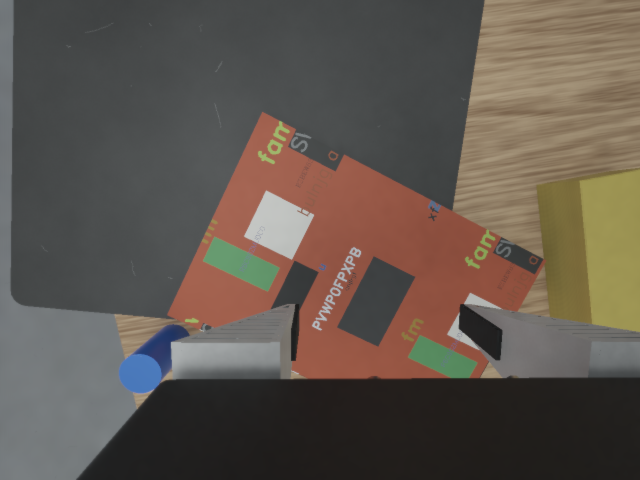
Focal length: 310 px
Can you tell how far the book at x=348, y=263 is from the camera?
218mm.
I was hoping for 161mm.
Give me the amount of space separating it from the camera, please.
218mm.
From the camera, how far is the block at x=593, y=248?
200mm.
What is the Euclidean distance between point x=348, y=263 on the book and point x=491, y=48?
183mm.
